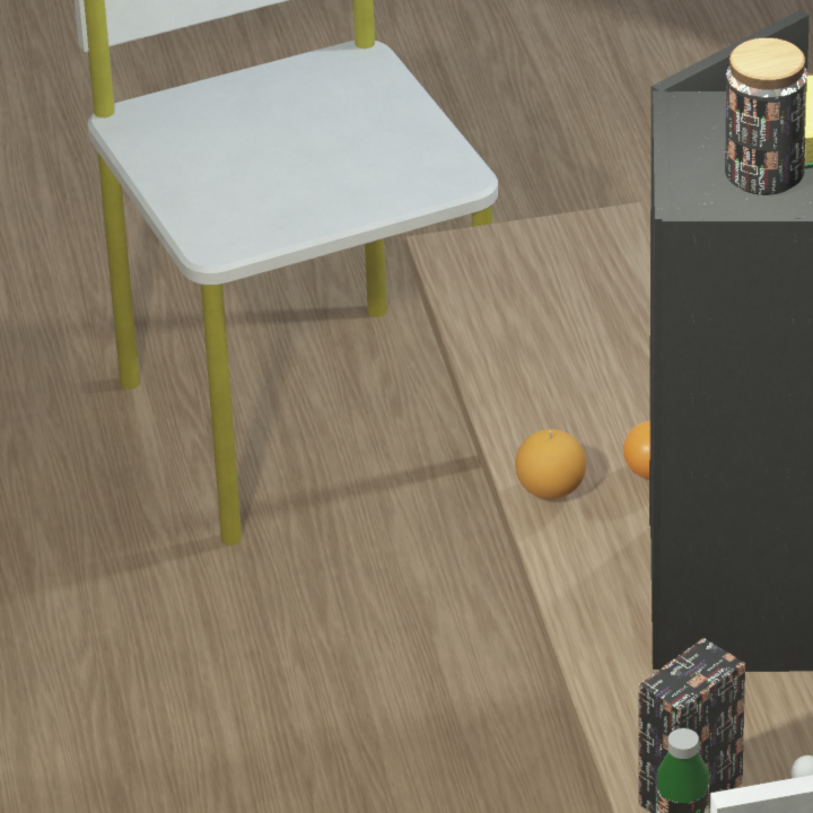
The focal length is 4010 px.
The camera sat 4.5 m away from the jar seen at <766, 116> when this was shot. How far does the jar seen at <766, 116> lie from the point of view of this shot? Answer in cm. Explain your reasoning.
Depth ≈ 450.0 cm (from the question)
No estimate is needed, so the answer is 450.0 cm.
